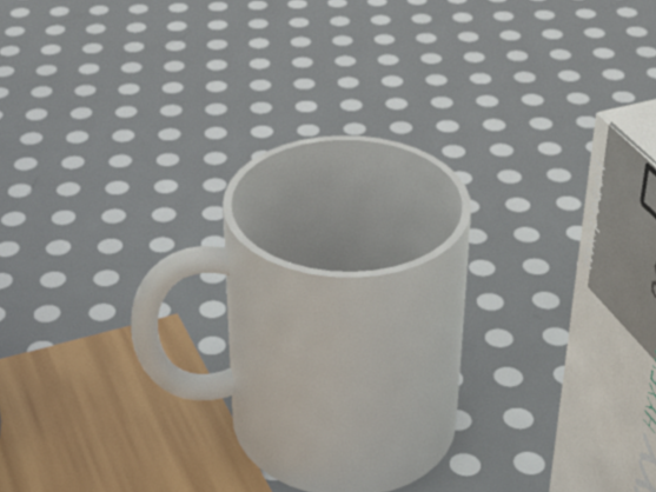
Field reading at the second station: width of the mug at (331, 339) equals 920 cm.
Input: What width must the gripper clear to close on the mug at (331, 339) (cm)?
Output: Roughly 11.8 cm. The 920 cm figure must have the wrong number or unit.
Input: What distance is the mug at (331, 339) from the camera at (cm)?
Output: 48.7 cm
